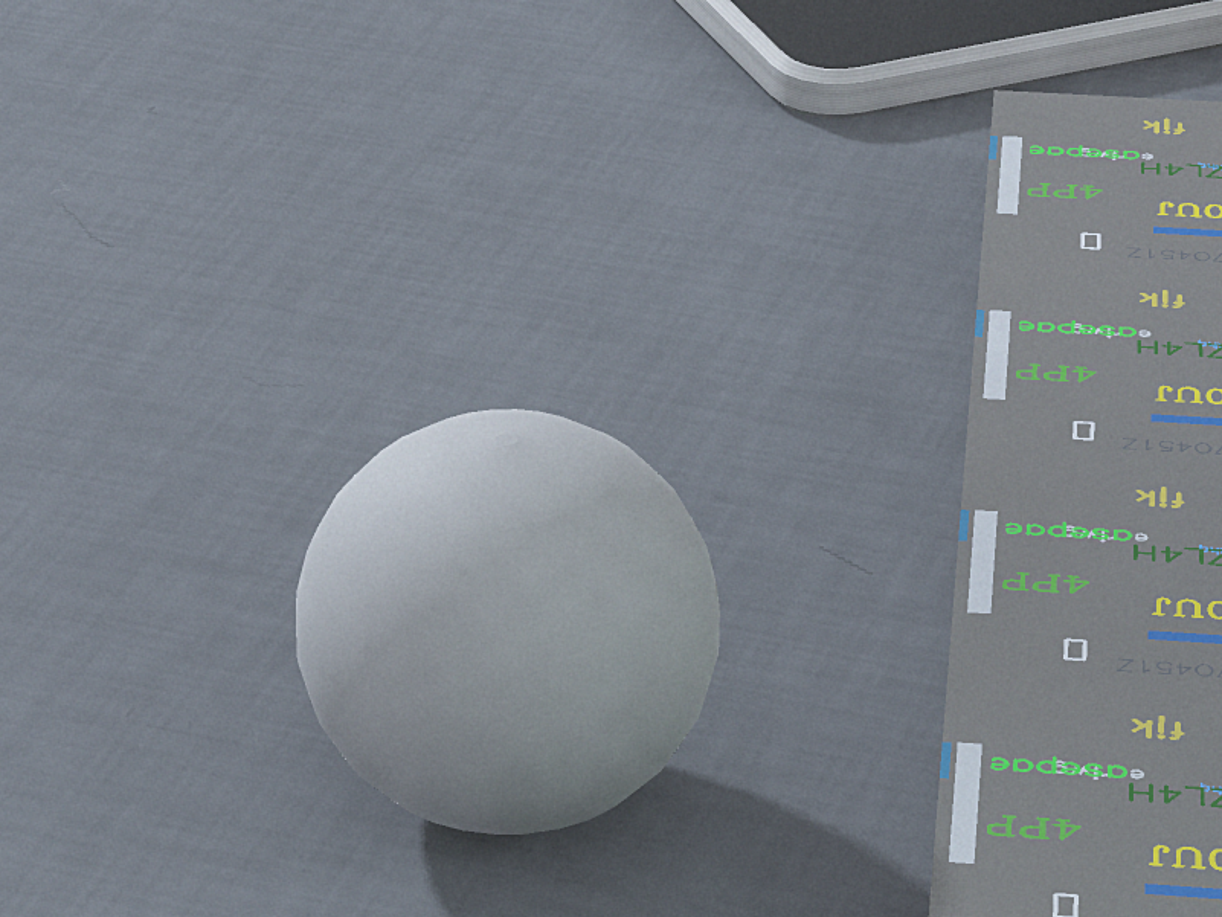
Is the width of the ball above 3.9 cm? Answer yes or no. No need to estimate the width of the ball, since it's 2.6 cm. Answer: No.
